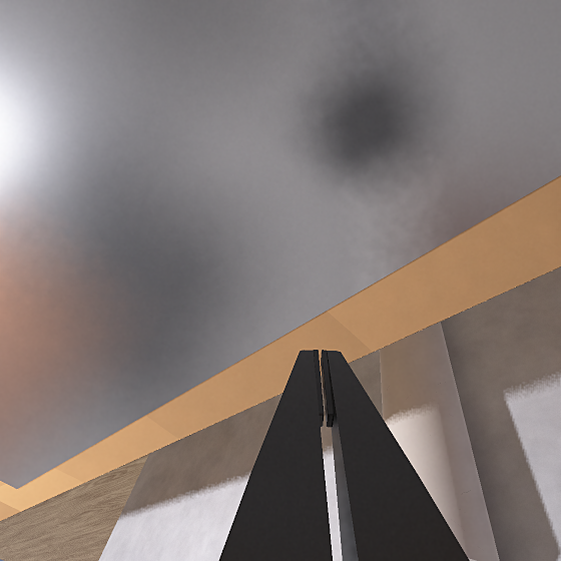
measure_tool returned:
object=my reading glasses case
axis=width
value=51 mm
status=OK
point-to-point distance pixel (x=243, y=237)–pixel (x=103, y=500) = 2460 mm
